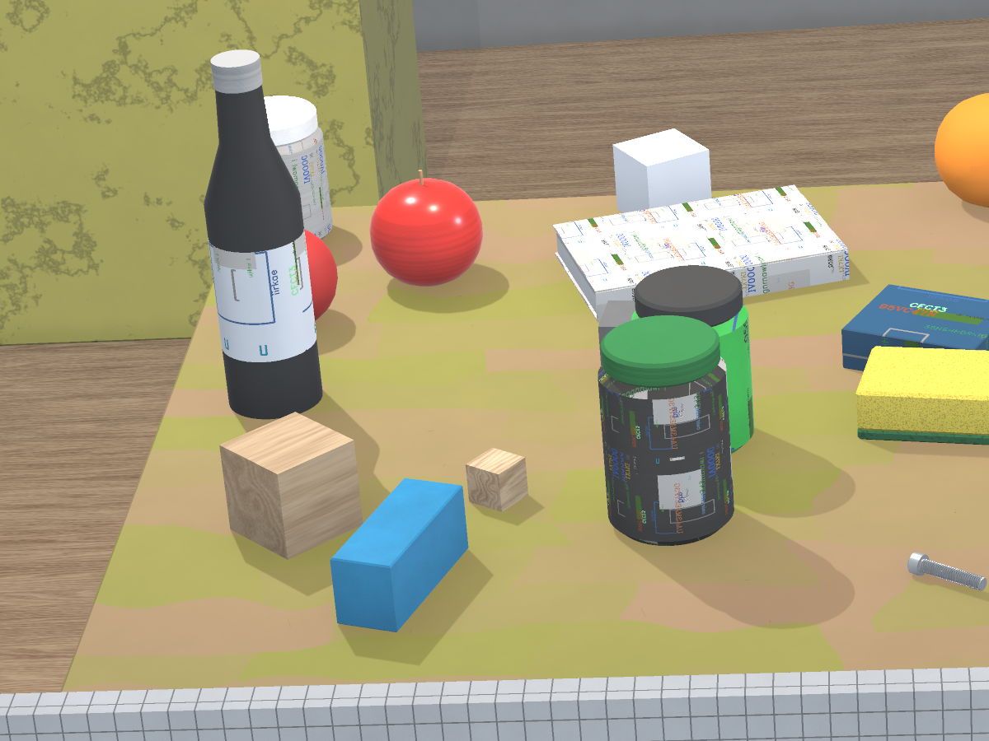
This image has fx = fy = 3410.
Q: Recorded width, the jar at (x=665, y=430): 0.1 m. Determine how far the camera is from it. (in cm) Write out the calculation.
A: Physical span = 10.0 cm (given)
Edge pixels: (601, 434), (728, 427)
Span in the image = √((728 - 601)² + (434 - 427)²) = 127 px
Depth = focal length × physical span / span in the image = 3410 × 10.0 / 127 = 268.5 cm
